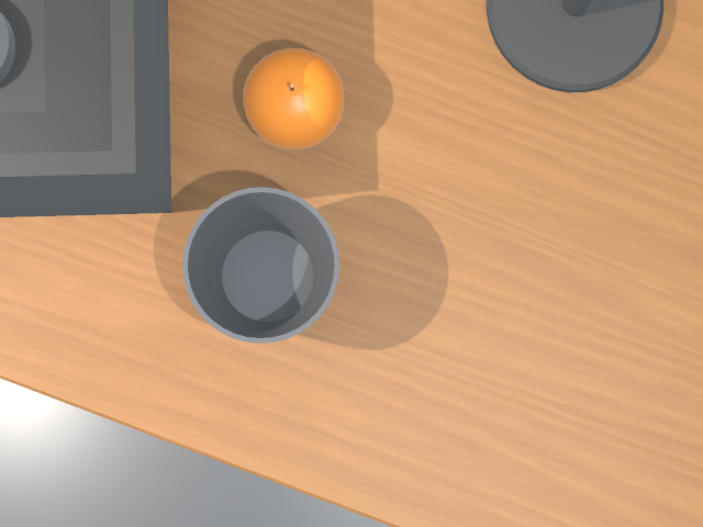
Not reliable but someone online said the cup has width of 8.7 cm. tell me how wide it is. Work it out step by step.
Distance ≈ 88.8 cm
Endpoints: (205, 320), (316, 209)
Apparent span = √((316 - 205)² + (320 - 209)²) = 157 px
Focal length ≈ 1520 px
Real span = distance · apparent span / focal length = 88.8 · 157 / 1520 = 9.2 cm
